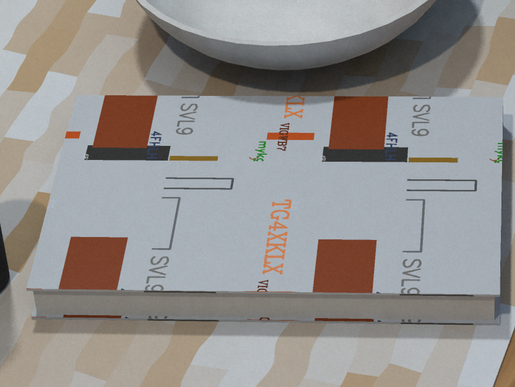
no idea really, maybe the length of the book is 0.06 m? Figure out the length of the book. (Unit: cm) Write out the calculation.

Depth ≈ 87.2 cm
Endpoints: (47, 205), (501, 211)
Apparent size = √((501 - 47)² + (211 - 205)²) = 454 px
Focal length ≈ 2250 px
Physical size = depth · apparent size / focal length = 87.2 · 454 / 2250 = 17.6 cm
